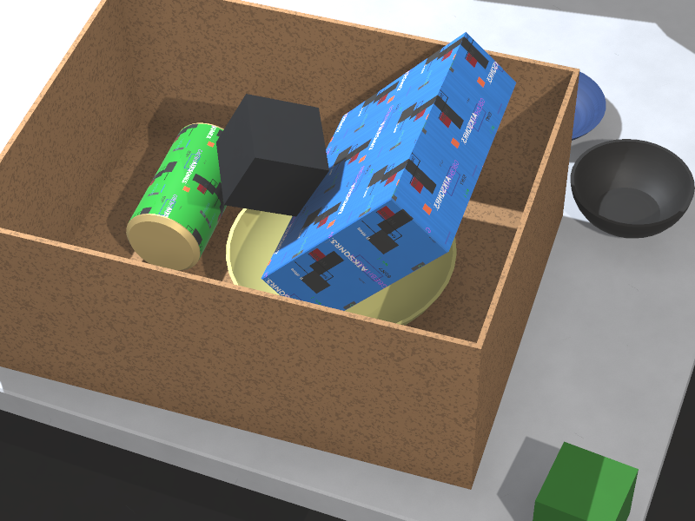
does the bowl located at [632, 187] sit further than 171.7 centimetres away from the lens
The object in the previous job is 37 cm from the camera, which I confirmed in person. no
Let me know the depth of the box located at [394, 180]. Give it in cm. 121.5 centimetres
